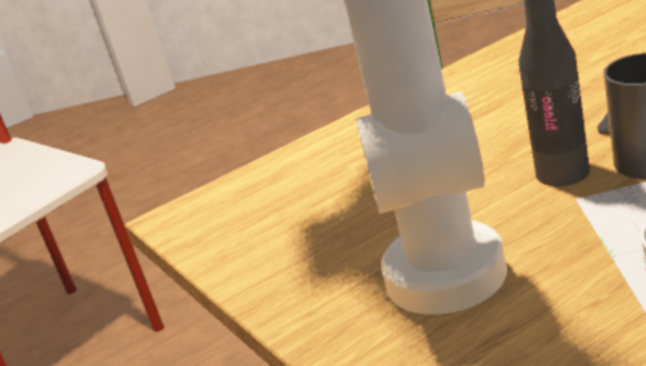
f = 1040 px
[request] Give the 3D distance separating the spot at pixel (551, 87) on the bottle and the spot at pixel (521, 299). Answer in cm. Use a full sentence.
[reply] The vector from the spot at pixel (551, 87) on the bottle to the spot at pixel (521, 299) has a length of 23.2 cm.
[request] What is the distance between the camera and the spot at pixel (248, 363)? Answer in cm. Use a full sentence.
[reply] Measured from the camera, the spot at pixel (248, 363) is 237.5 cm away.
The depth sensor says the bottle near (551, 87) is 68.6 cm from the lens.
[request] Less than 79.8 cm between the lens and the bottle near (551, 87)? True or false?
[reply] true
